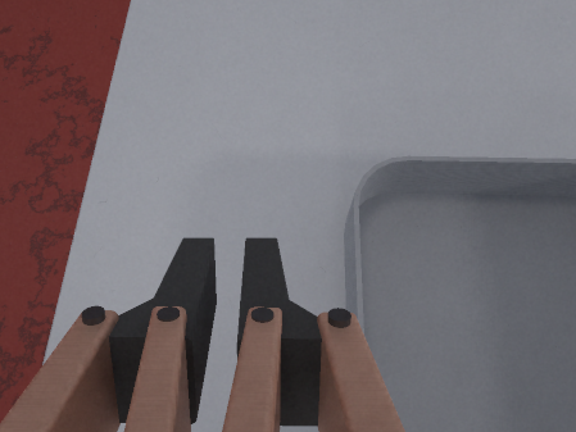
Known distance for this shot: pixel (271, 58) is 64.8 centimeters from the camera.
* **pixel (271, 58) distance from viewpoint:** 64.8 centimeters.
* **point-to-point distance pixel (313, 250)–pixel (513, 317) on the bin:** 20.8 centimeters.
